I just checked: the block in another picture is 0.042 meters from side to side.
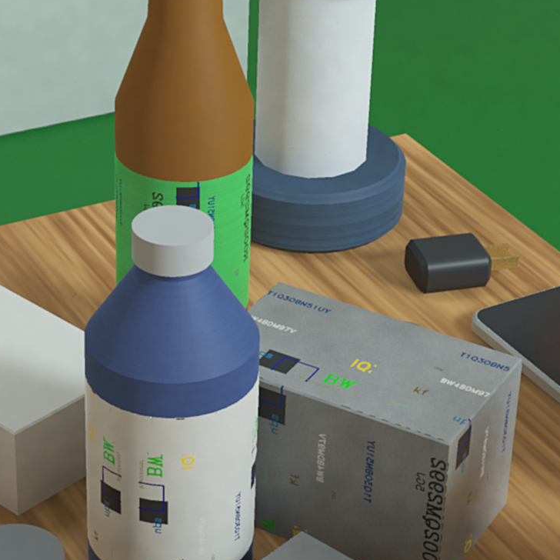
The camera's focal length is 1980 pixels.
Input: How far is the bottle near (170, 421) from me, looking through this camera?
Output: about 0.727 meters
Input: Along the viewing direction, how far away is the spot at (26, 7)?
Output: about 2.723 meters
